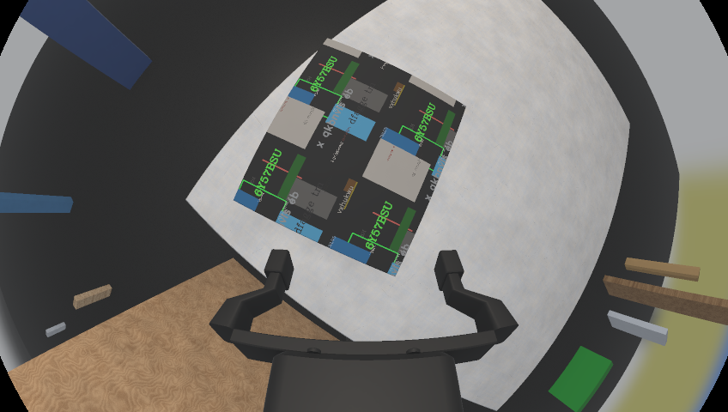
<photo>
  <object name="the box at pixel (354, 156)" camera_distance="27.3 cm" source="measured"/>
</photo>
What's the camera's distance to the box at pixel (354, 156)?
27.3 cm.
